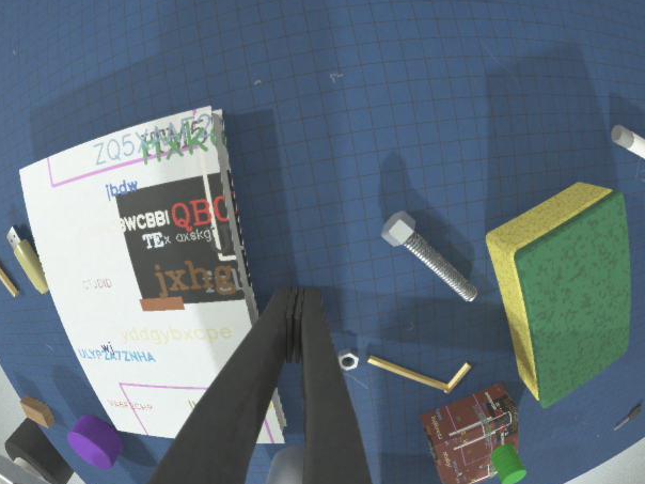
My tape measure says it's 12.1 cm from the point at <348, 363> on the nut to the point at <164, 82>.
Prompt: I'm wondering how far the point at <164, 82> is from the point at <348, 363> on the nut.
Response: 12.1 cm.

